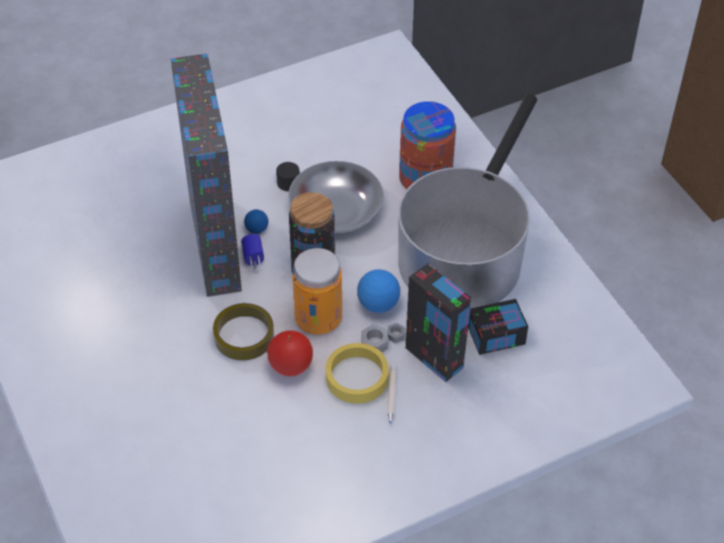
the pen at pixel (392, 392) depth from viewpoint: 1.98 metres
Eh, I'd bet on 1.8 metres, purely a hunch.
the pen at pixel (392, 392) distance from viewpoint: 1.98 metres
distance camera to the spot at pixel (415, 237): 2.18 metres
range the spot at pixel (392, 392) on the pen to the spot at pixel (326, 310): 0.16 metres
